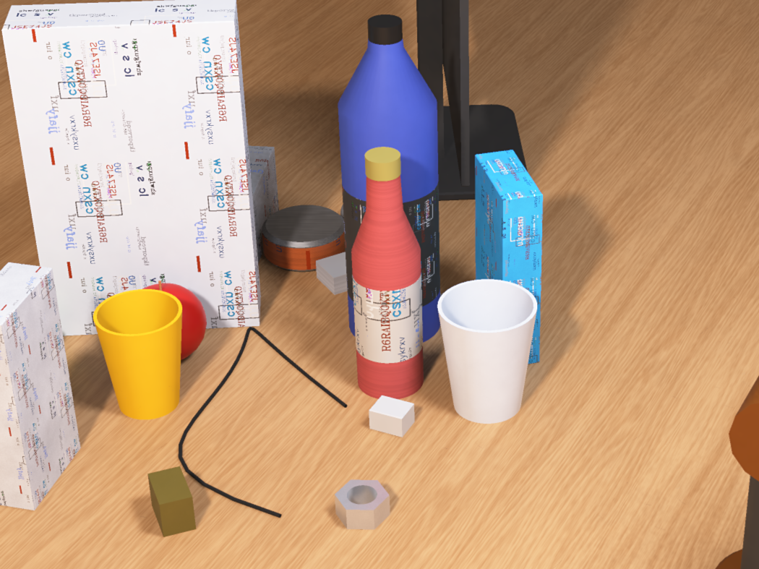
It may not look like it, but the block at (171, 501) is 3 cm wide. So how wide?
3 cm

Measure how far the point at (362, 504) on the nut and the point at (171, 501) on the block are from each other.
14 cm

